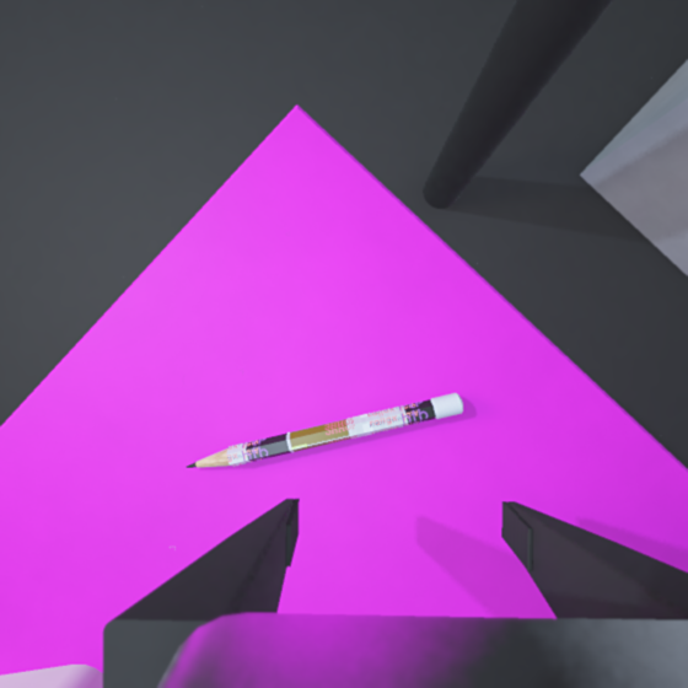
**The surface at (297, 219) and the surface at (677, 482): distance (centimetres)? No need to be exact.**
24 centimetres.

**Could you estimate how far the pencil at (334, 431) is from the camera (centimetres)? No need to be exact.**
18 centimetres.

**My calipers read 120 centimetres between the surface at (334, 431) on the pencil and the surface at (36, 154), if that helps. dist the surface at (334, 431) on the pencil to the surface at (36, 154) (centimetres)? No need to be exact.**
120 centimetres.

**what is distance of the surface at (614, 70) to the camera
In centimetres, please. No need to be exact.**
93 centimetres.

